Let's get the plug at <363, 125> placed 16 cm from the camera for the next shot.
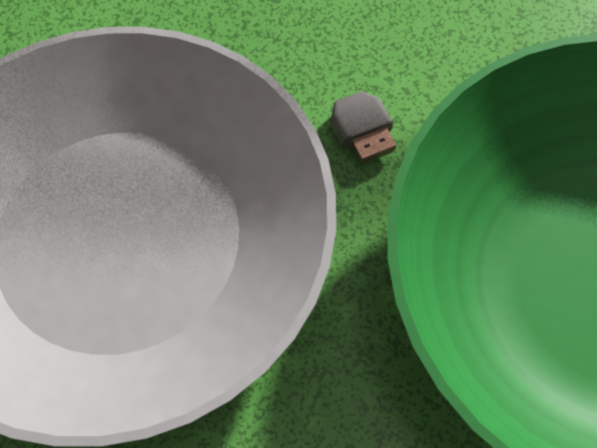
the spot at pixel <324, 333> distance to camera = 28.6 cm.
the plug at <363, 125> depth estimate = 31.1 cm.
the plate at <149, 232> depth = 29.9 cm.
